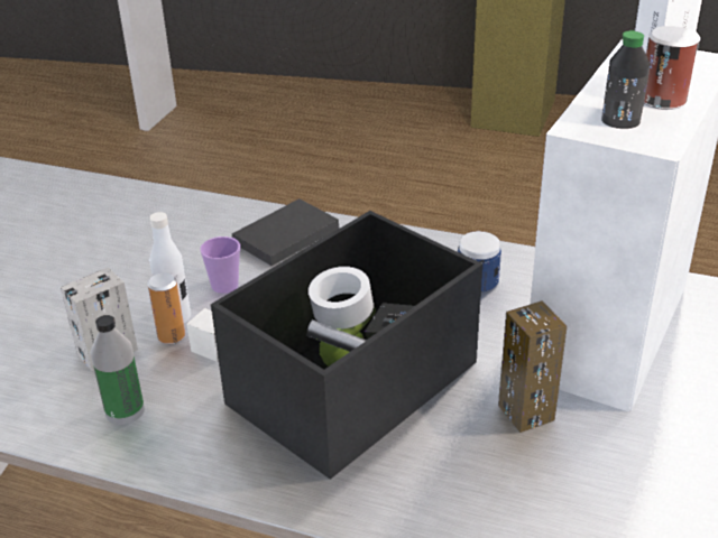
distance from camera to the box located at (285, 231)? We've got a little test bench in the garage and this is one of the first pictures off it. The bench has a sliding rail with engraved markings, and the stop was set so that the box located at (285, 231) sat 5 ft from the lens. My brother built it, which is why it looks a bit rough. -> 5 ft
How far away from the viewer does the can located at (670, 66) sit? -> 3 ft
